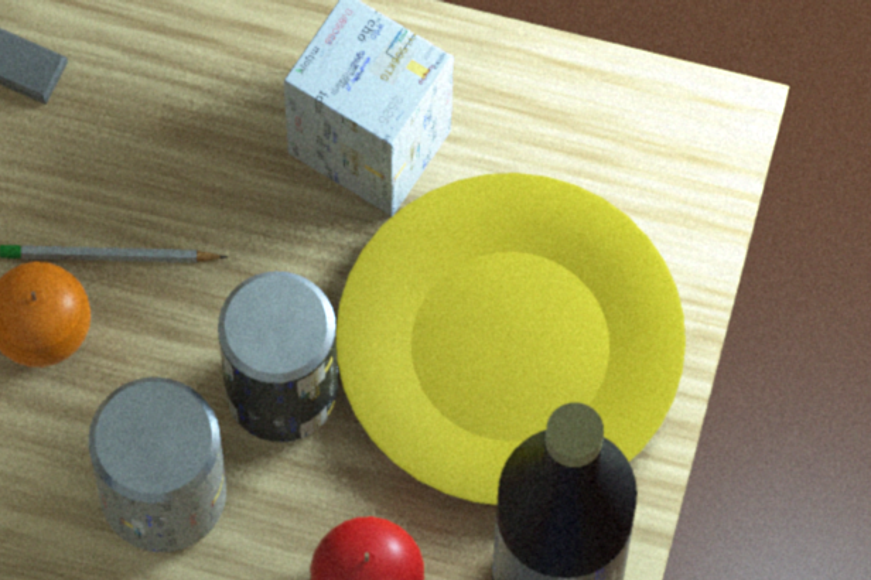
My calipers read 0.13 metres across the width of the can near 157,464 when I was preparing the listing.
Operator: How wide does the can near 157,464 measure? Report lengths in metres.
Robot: 0.13 metres
